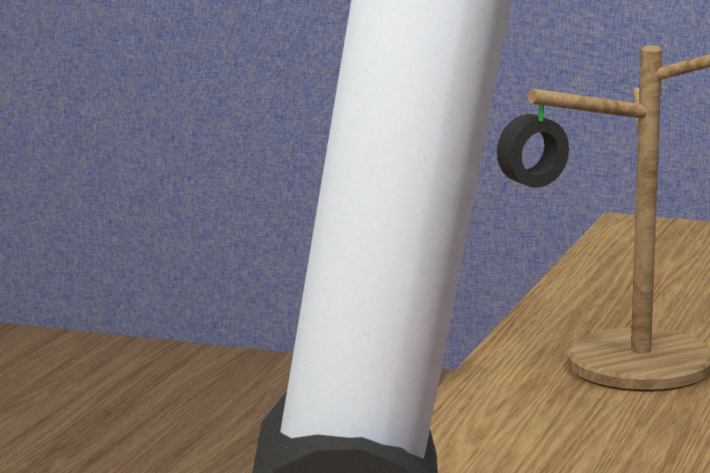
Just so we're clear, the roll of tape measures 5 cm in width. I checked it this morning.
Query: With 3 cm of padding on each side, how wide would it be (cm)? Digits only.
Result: 11
